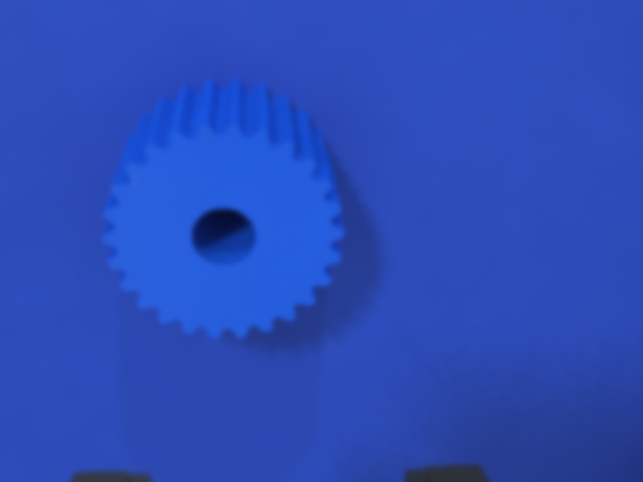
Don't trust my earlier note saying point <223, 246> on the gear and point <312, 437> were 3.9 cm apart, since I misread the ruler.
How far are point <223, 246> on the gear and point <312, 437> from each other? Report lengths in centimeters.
roughly 4.6 cm
